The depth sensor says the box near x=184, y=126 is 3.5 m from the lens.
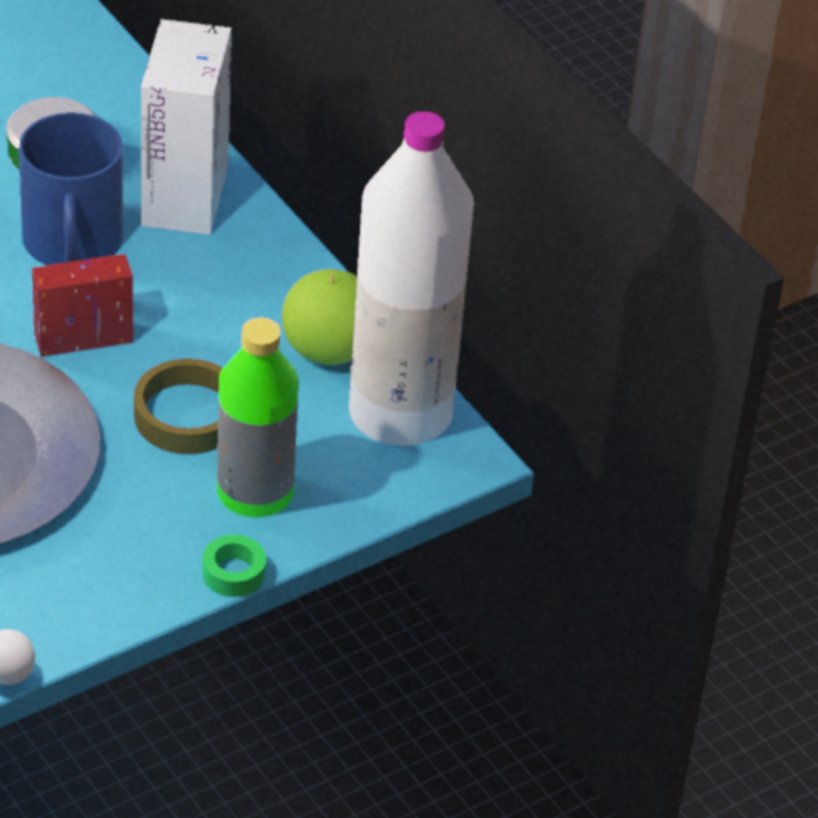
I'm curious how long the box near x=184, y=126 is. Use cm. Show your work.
Distance from the camera = 350.0 cm (from the question)
Edge pixels: (182, 230), (187, 23)
Size in pixels = √((187 − 182)² + (230 − 23)²) = 207 px
Focal length ≈ 3210 px
Physical size = distance from the camera × size in pixels ÷ focal length = 350.0 × 207 ÷ 3210 = 22.6 cm
